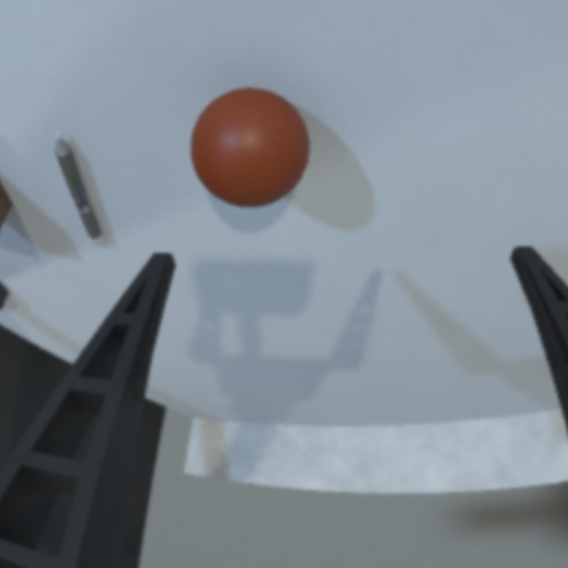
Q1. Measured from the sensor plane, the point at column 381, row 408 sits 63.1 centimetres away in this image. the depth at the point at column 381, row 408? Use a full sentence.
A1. The point at column 381, row 408 has a depth from the camera of 63.1 centimetres.

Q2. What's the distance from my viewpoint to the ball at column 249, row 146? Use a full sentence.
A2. The distance from the camera to the ball at column 249, row 146 is 13.9 centimetres.

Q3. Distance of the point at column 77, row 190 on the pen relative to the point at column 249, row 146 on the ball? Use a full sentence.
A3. The vector from the point at column 249, row 146 on the ball to the point at column 77, row 190 on the pen has a length of 13.1 centimetres.

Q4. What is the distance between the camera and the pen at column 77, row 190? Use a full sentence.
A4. The camera is separated from the pen at column 77, row 190 by 22.6 centimetres.

